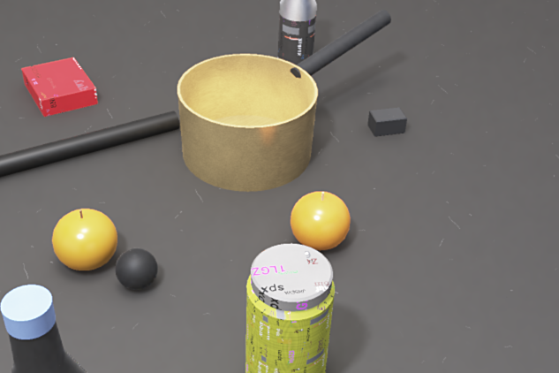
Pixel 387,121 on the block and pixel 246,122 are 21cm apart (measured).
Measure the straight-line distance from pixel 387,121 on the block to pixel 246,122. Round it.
21cm.

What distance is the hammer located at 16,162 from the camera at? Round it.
105cm.

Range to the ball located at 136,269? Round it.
88cm.

